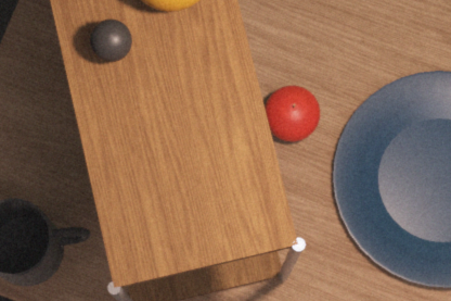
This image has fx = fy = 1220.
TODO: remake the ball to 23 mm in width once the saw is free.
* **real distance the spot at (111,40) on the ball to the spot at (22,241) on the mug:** 359 mm.
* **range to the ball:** 1109 mm.
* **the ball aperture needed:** 38 mm.
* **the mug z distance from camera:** 1386 mm.
